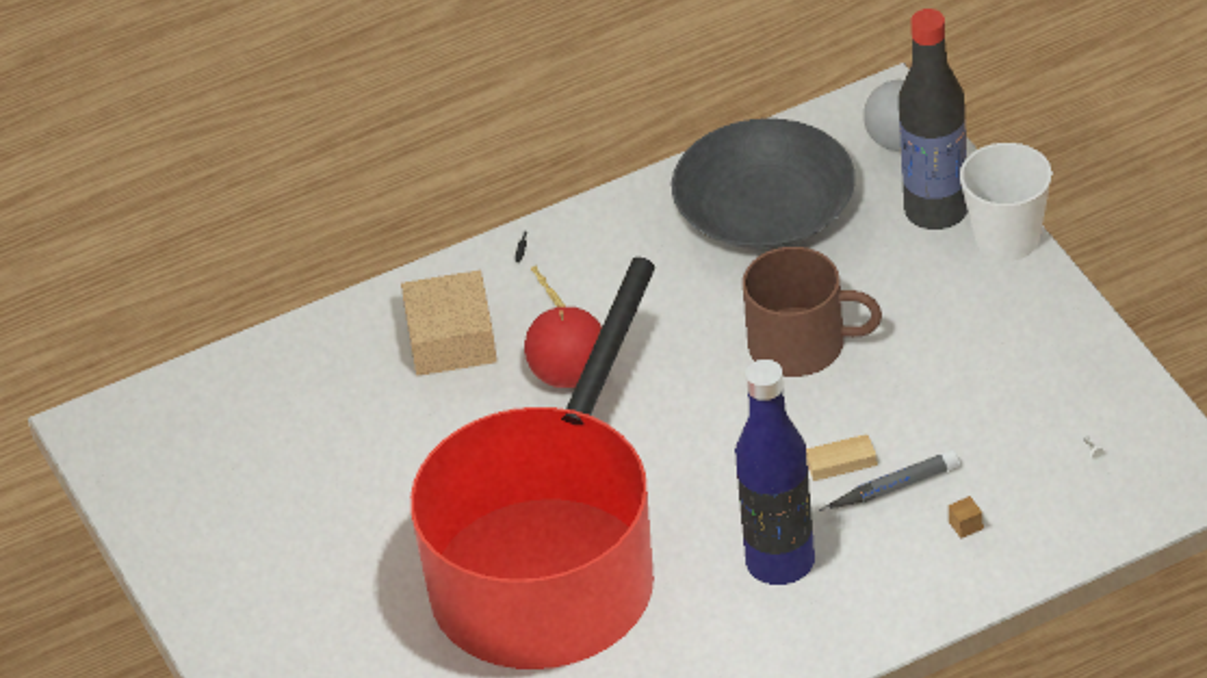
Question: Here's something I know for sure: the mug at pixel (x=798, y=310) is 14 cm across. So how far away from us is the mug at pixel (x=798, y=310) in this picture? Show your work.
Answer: Physical size: about 14.0 cm (from the question)
Edges: (747, 269), (839, 352)
Apparent size = sqrt((839 - 747)^2 + (352 - 269)^2) = 124 px
Focal length: about 4580 px
Depth = focal length * physical size / apparent size = 4580 * 14.0 / 124 = 517.1 cm
